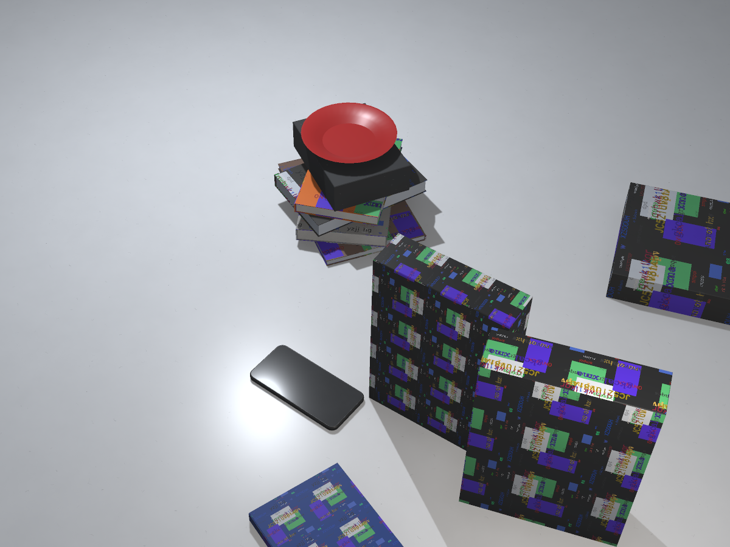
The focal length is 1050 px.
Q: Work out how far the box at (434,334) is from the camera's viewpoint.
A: roughly 4.1 ft
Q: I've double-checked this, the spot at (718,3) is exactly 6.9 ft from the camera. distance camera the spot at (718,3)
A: 6.9 ft
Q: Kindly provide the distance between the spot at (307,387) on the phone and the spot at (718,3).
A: roughly 4.1 ft
